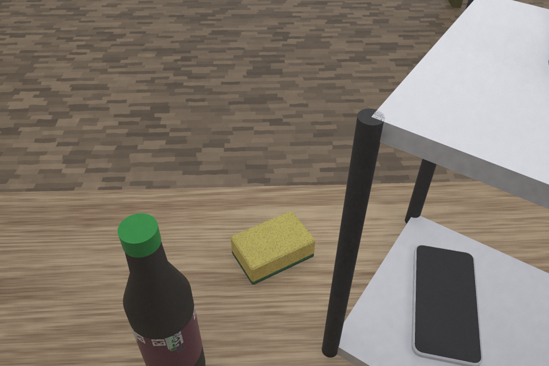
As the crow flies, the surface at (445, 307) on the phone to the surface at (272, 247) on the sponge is 21.1 centimetres.
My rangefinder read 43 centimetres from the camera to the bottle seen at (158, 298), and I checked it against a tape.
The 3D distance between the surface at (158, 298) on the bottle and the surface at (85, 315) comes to 23 centimetres.
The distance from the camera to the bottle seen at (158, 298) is 43 centimetres.
